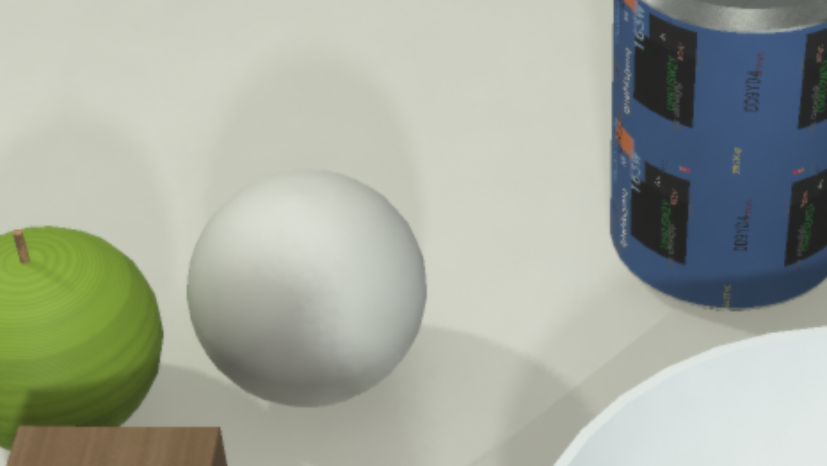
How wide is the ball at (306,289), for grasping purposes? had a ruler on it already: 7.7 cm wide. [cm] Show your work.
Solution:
Physical size ≈ 7.7 cm (from the question)
No estimate is needed, so the answer is 7.7 cm.
